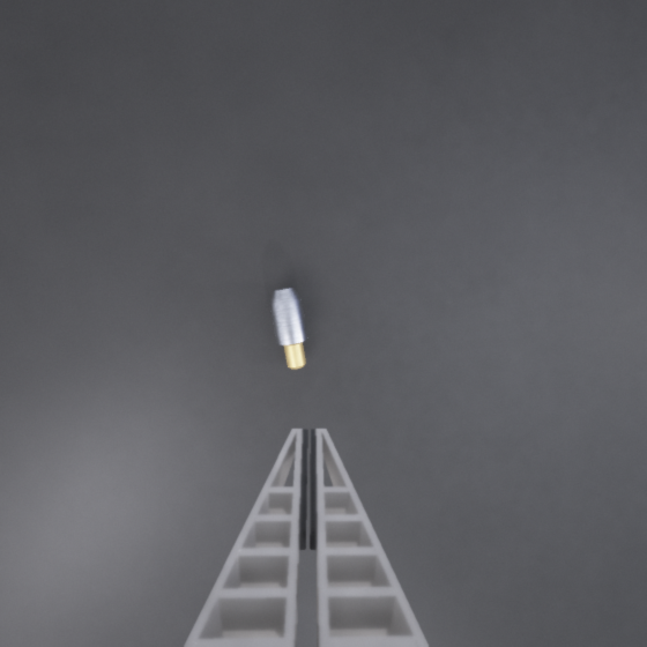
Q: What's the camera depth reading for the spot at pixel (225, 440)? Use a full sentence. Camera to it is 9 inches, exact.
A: Relative to the camera, the spot at pixel (225, 440) sits at a depth of 9 inches.
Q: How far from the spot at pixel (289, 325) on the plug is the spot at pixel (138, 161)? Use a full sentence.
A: Measured point to point, the spot at pixel (289, 325) on the plug and the spot at pixel (138, 161) are 4 inches apart.
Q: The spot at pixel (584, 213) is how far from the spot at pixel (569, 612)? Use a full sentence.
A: A string stretched from the spot at pixel (569, 612) to the spot at pixel (584, 213) would measure 10 inches.
